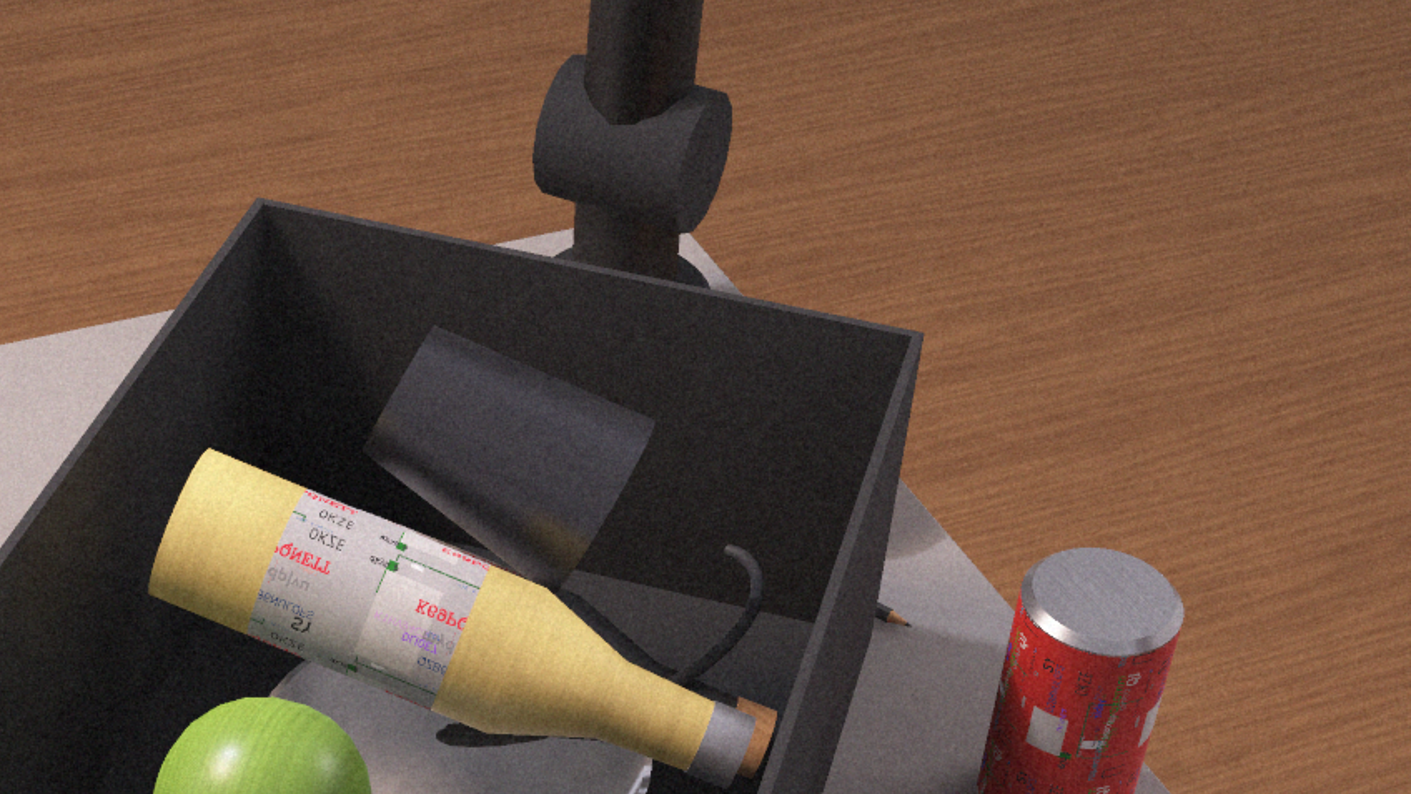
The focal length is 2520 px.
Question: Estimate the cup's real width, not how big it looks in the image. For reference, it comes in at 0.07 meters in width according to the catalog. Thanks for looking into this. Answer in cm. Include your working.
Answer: Real size = 7.0 cm, as given
No estimate is needed, so the answer is 7.0 cm.
